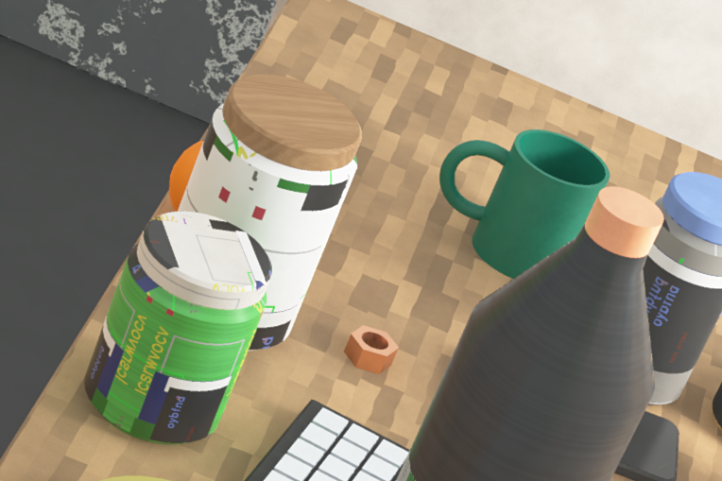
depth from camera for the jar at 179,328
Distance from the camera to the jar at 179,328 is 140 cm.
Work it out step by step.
Depth = 140.0 cm (as stated)
So the depth is 140.0 cm.
